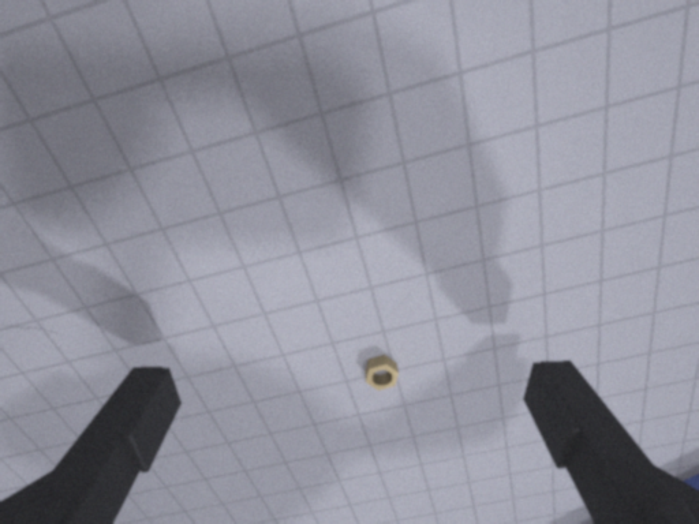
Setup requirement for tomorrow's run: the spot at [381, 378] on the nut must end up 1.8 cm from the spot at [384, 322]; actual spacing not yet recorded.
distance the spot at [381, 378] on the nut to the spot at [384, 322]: 2.1 cm.
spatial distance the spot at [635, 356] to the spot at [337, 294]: 10.1 cm.
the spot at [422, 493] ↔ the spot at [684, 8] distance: 17.2 cm.
